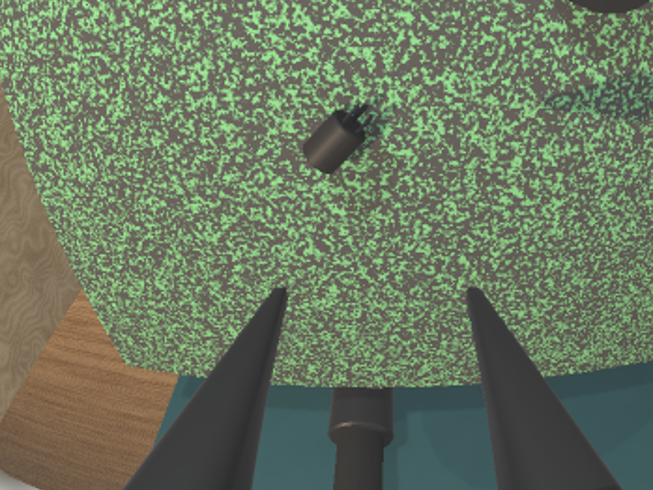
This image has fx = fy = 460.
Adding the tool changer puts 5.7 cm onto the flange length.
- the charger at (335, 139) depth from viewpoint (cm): 31.6
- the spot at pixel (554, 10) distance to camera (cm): 26.3
